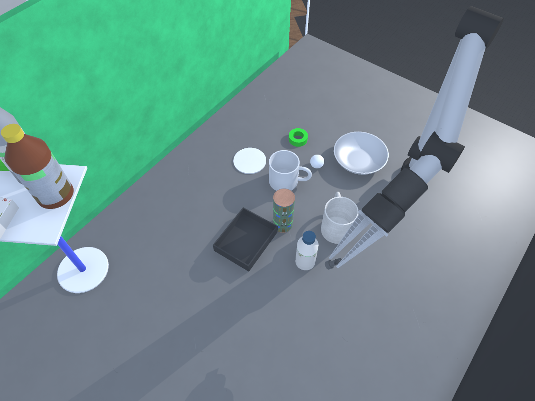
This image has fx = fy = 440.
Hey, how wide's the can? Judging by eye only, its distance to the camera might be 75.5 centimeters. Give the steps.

Distance from the camera ≈ 108.8 cm
Edges: (272, 210), (293, 210)
Size in the image = 293 - 272 = 21 px
Actual size = distance from the camera · size in the image / focal length = 108.8 · 21 / 440 = 5.2 cm
